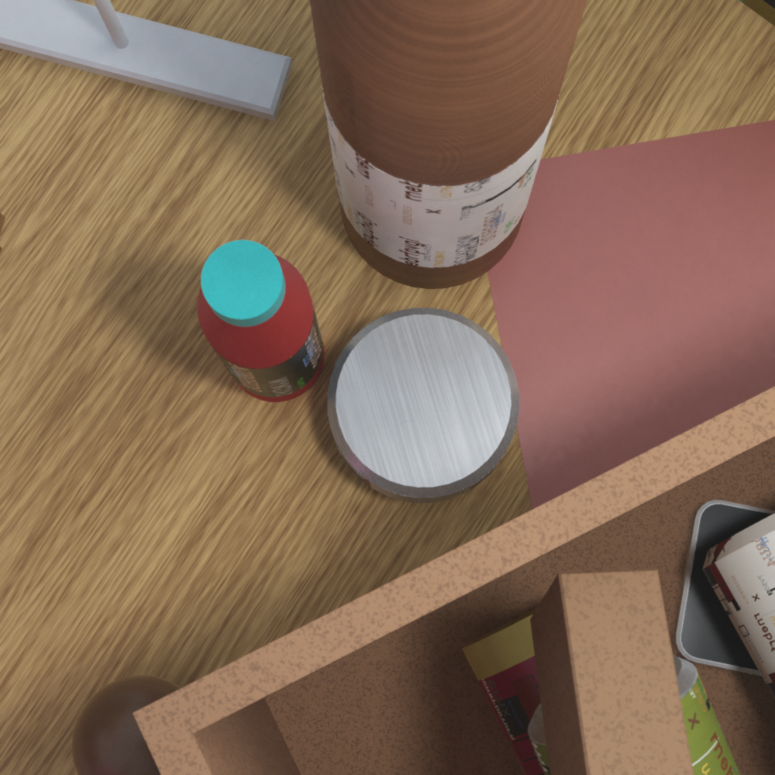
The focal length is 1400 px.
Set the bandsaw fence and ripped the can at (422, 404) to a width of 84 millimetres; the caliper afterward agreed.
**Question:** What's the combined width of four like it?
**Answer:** 336 millimetres

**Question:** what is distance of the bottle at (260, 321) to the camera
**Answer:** 520 millimetres

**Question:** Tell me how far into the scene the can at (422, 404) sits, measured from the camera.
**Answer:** 612 millimetres

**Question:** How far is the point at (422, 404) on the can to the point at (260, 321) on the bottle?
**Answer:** 116 millimetres

